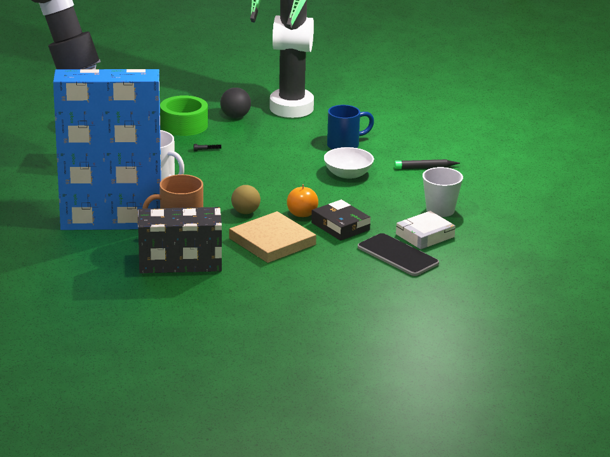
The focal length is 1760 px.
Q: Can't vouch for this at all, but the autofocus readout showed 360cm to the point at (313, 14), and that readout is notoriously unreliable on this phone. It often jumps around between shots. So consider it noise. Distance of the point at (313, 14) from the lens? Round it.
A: 436cm
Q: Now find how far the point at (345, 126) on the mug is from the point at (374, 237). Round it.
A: 39cm
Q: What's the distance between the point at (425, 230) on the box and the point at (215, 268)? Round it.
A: 41cm
